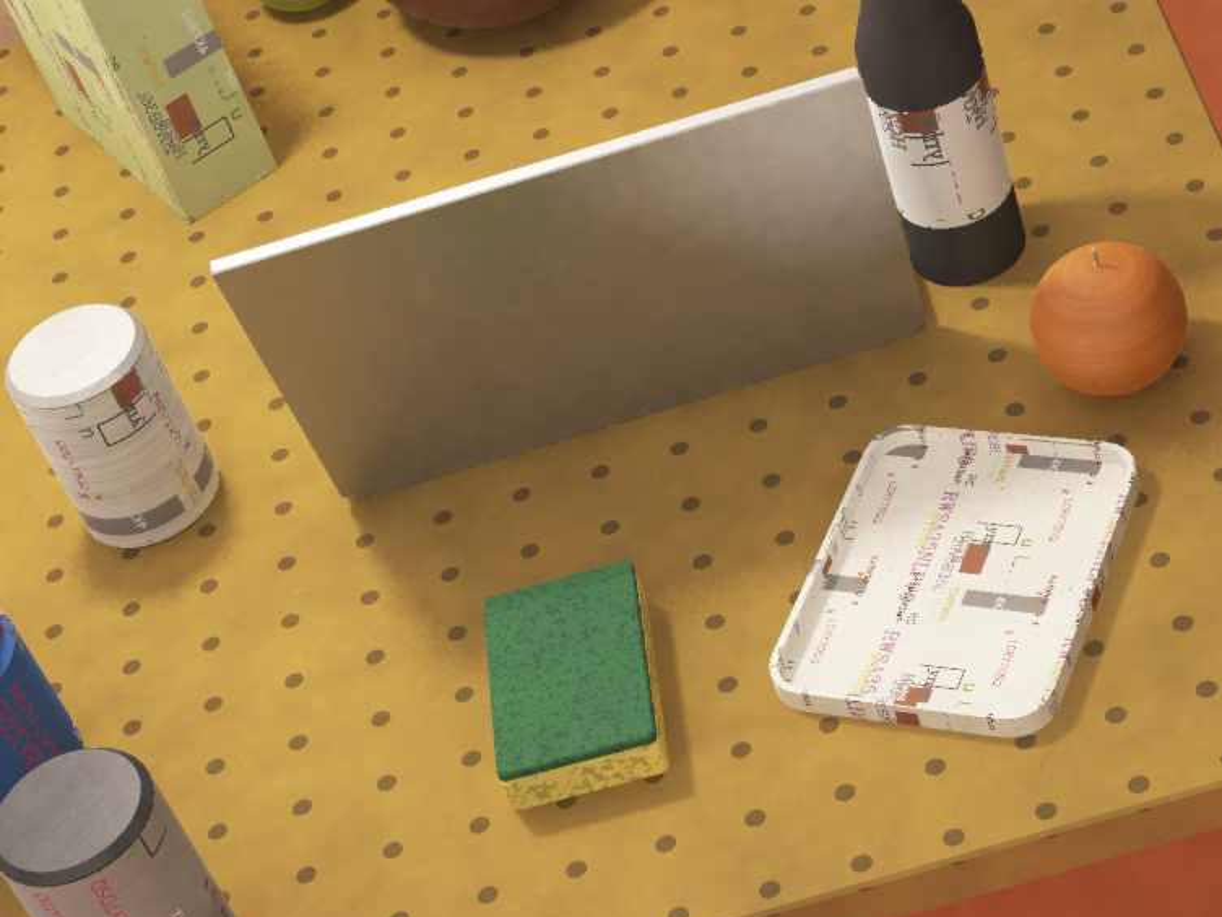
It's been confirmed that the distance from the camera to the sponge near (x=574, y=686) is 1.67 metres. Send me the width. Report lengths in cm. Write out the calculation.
Distance ≈ 167.0 cm (your figure)
Endpoints: (491, 696), (655, 674)
Size in pixels = √((655 − 491)² + (696 − 674)²) = 165 px
Focal length ≈ 3050 px
Actual size = distance × size in pixels ÷ focal length = 167.0 × 165 ÷ 3050 = 9.0 cm
